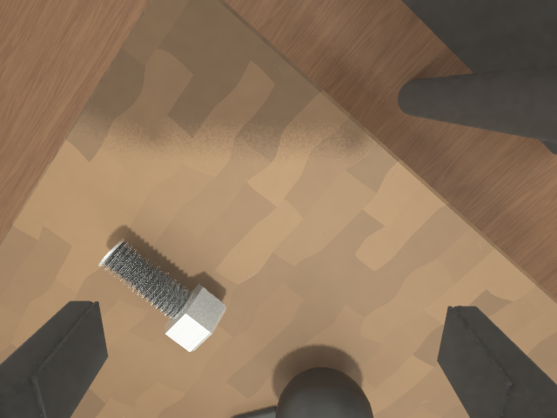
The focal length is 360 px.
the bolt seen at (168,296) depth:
0.198 metres
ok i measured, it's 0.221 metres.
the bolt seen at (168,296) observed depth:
0.221 metres
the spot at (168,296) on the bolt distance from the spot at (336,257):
0.11 metres
